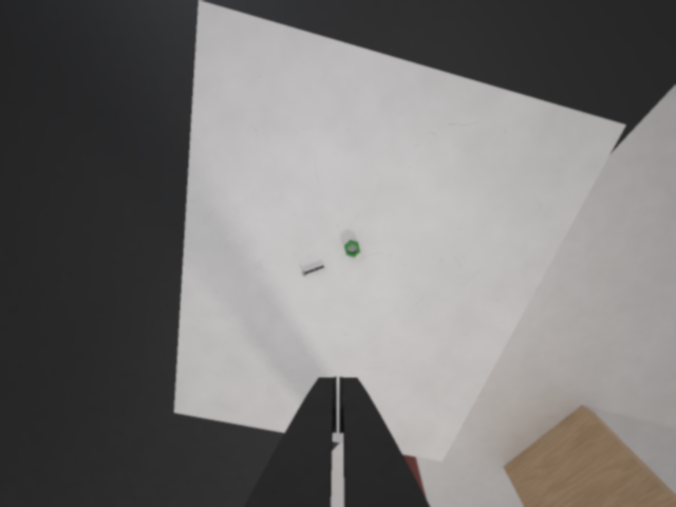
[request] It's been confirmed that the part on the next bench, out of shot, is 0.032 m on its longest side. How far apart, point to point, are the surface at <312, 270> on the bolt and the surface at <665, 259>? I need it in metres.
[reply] The distance is about 1.877 m.
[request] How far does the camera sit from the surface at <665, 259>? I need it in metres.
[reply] Estimated at 1.302 m.
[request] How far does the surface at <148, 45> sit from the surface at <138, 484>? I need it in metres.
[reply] Around 0.607 m, point to point.
